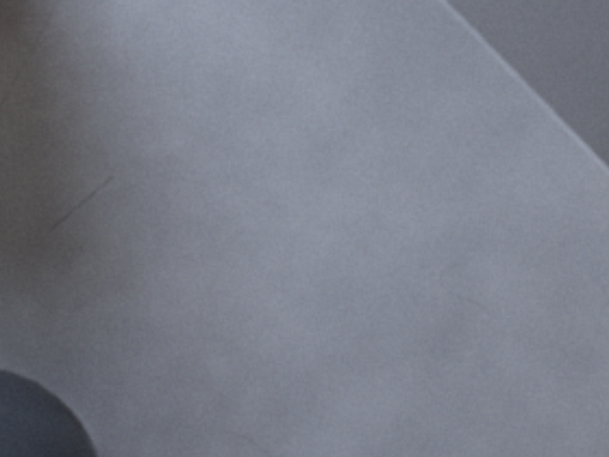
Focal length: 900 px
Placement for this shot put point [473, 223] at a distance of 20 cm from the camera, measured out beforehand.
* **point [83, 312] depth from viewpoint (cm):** 18
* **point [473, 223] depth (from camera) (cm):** 20
